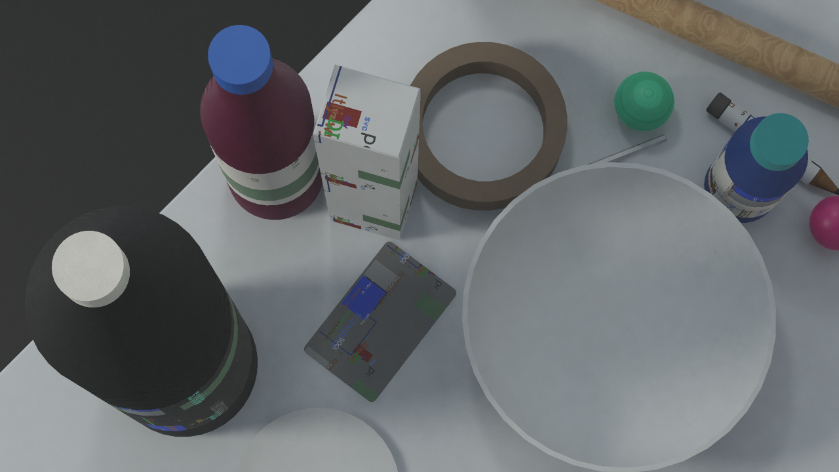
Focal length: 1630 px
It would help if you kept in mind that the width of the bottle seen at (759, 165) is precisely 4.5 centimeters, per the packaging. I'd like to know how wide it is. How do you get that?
Actual size = 4.5 cm (given)
There's nothing to calculate: the width is 4.5 cm.
